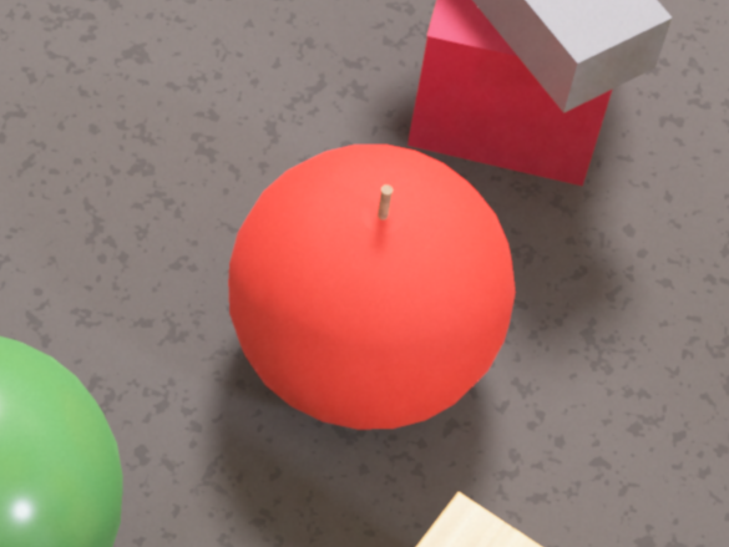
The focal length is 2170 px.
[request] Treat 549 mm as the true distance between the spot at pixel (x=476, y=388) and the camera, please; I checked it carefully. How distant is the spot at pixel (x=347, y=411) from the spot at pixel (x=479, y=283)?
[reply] 43 mm
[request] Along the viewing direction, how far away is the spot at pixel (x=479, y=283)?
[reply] 502 mm
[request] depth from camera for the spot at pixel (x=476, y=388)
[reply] 549 mm
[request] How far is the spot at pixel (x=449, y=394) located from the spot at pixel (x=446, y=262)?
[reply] 34 mm
